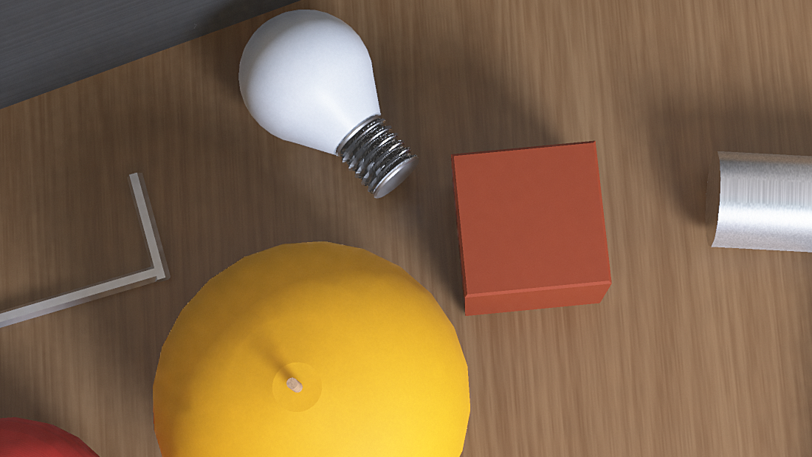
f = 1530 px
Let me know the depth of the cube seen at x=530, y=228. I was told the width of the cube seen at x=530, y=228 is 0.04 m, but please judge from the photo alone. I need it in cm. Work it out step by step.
True size ≈ 3.8 cm
Edge pixels: (458, 235), (604, 221)
Size in the image = sqrt((604 - 458)^2 + (235 - 221)^2) = 147 px
Depth = focal length * true size / size in the image = 1530 * 3.8 / 147 = 39.6 cm
